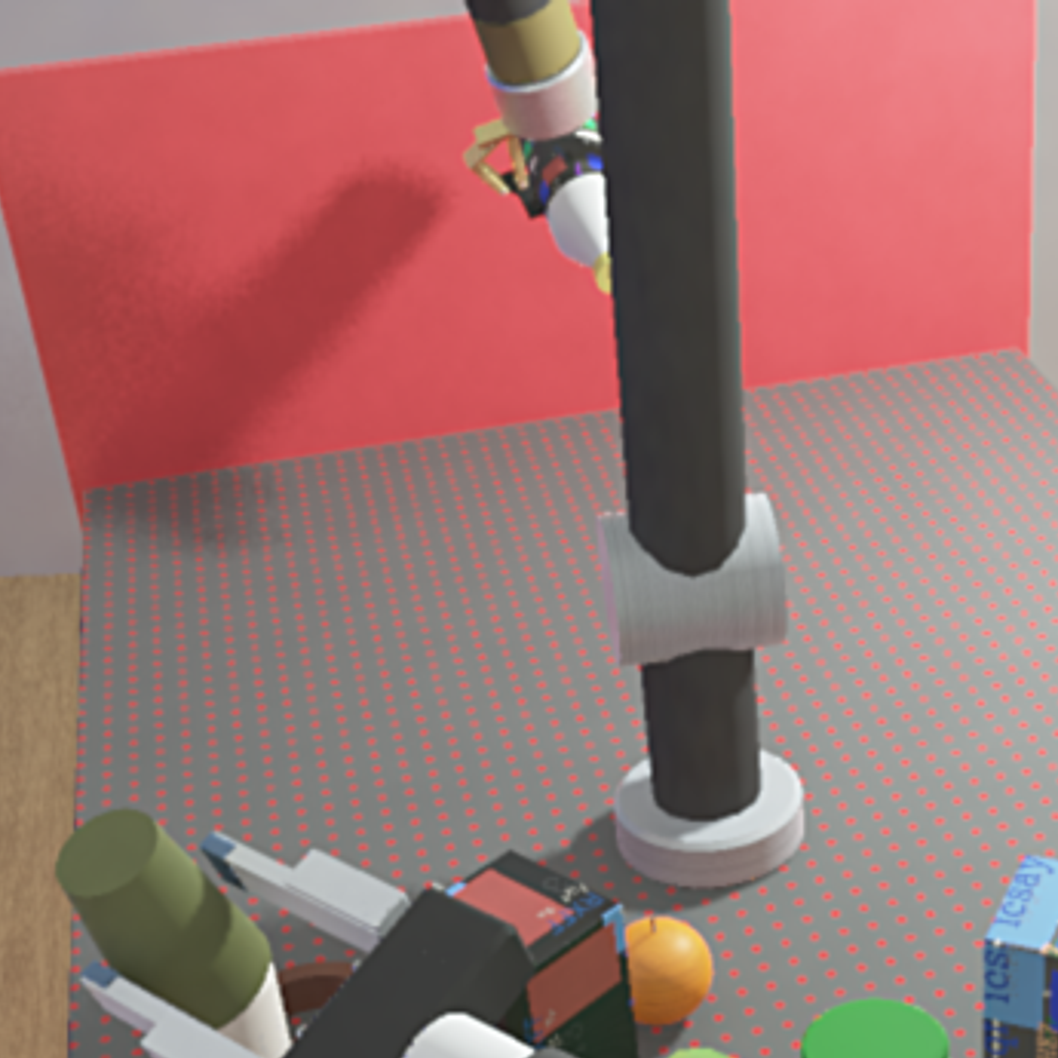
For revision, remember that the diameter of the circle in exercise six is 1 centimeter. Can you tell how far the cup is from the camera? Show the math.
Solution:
Physical span ≈ 5.4 cm
Opposite edges: (113, 967), (206, 874)
Span in pixels = √((206 − 113)² + (967 − 874)²) = 132 px
Focal length ≈ 2130 px
Distance from the camera = focal length × physical span ÷ span in pixels = 2130 × 5.4 ÷ 132 = 87.1 cm
